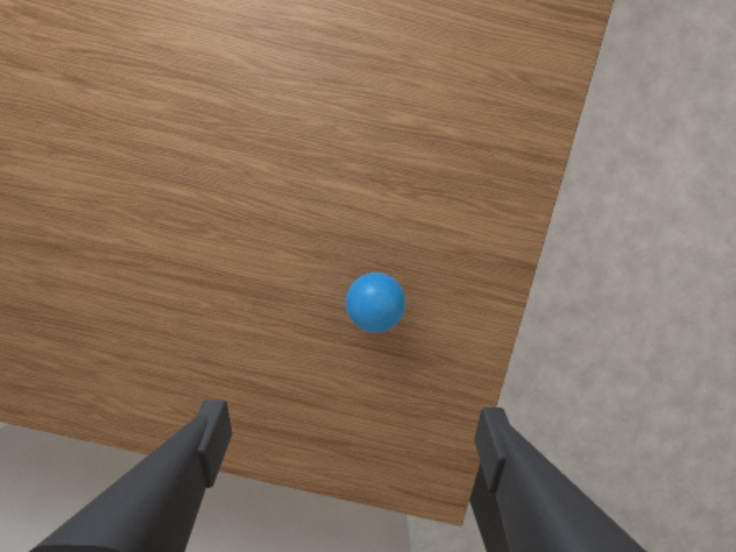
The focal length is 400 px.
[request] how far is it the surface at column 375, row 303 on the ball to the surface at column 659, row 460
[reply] roughly 140.5 centimetres
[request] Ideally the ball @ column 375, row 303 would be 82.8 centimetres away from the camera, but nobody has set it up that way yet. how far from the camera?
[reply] roughly 41.5 centimetres
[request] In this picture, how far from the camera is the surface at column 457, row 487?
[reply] roughly 51 centimetres
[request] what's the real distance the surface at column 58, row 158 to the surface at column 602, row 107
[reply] roughly 130.1 centimetres
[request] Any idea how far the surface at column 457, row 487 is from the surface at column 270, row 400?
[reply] roughly 26.4 centimetres
